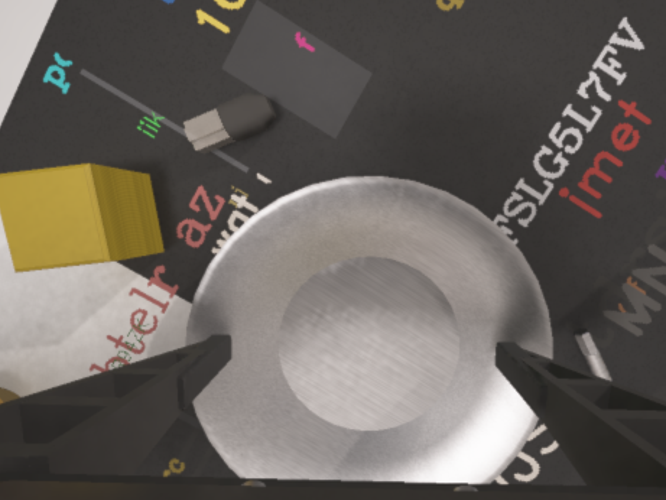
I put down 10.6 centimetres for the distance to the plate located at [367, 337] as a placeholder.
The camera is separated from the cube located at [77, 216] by 12.1 centimetres.
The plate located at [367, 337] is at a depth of 14.5 centimetres.
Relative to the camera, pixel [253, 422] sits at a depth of 14.4 centimetres.
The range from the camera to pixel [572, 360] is 14 centimetres.
